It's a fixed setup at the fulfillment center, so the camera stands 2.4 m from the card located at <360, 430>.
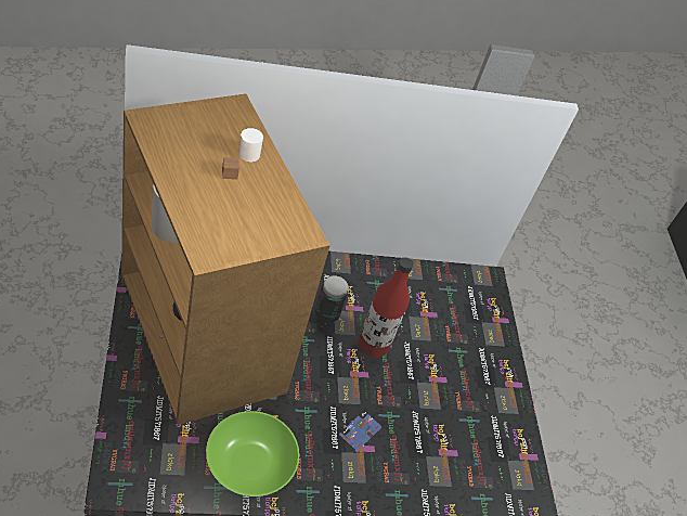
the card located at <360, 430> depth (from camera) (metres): 2.4
